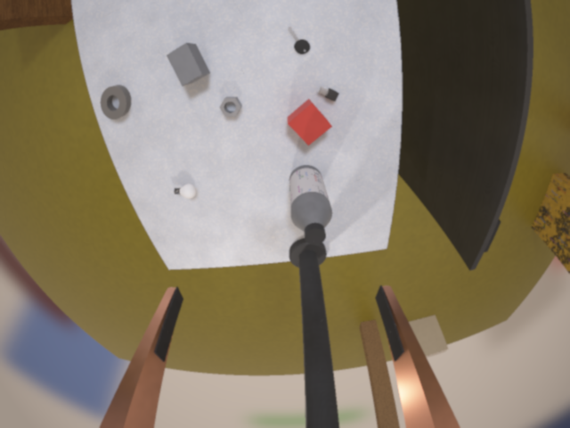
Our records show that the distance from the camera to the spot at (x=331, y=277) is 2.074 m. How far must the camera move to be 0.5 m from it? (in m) 1.574
